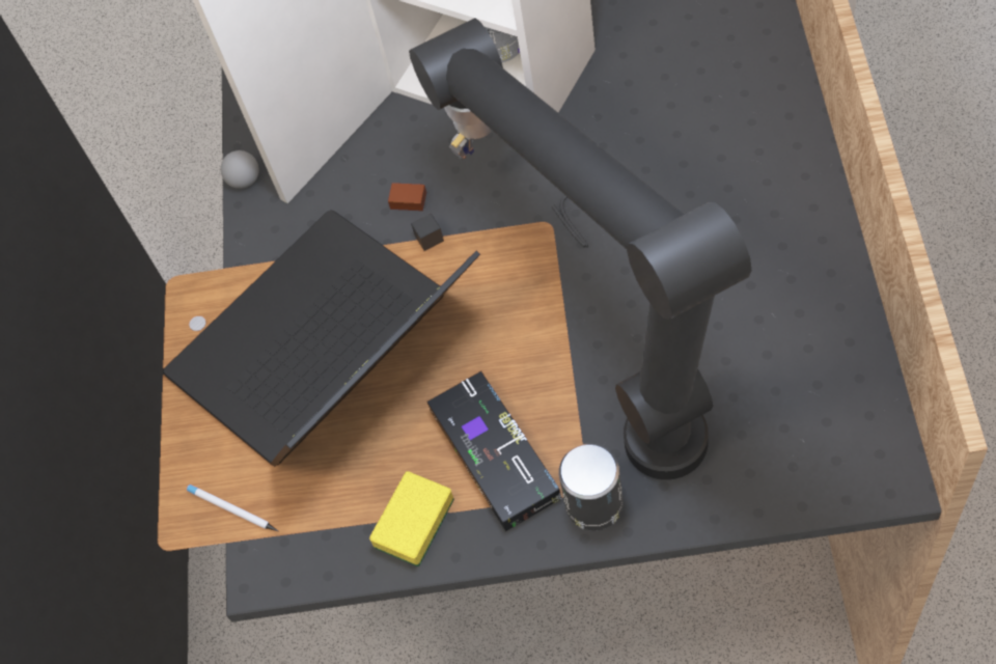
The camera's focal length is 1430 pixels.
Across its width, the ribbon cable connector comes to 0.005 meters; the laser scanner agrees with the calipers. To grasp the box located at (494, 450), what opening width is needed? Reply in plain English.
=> Edge to edge, the box located at (494, 450) spans 0.09 meters.
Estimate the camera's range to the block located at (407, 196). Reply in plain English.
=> Relative to the camera, the block located at (407, 196) sits at a depth of 2.09 meters.
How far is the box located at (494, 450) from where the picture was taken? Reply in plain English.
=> Measured from the camera, the box located at (494, 450) is 1.85 meters away.
